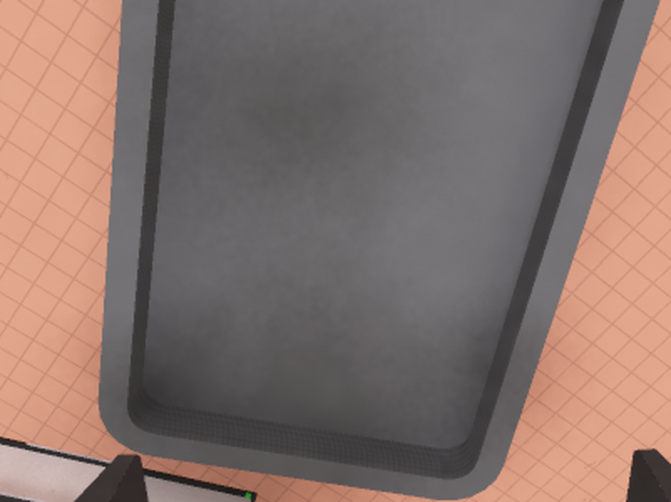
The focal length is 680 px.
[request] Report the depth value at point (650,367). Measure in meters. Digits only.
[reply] 0.198
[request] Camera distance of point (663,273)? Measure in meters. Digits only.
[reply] 0.186
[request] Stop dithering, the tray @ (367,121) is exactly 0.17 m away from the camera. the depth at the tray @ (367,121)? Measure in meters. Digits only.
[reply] 0.17
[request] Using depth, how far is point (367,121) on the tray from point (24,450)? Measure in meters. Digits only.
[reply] 0.146
